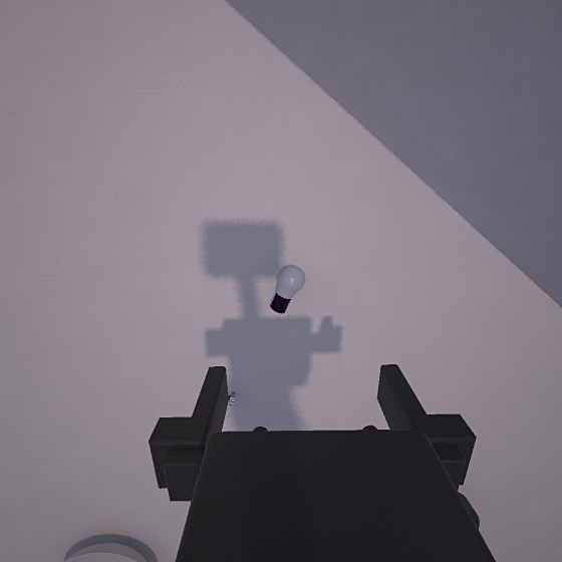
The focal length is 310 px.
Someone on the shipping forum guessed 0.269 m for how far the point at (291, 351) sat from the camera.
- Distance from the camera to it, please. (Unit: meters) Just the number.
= 0.282
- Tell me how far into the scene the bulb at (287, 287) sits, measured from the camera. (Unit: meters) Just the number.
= 0.238
